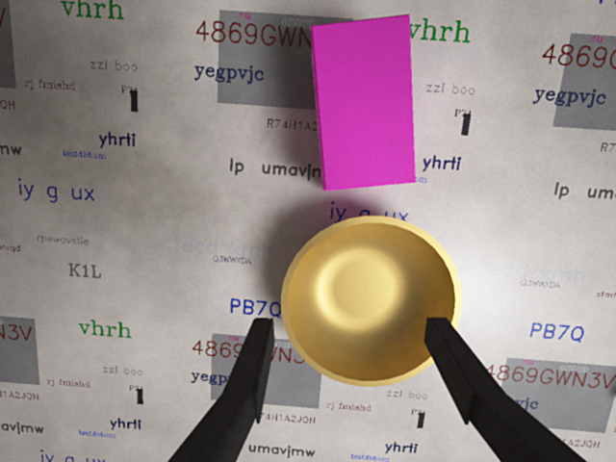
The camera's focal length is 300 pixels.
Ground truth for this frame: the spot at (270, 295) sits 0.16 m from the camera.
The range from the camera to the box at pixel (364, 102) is 0.11 m.
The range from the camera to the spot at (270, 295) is 0.16 m.
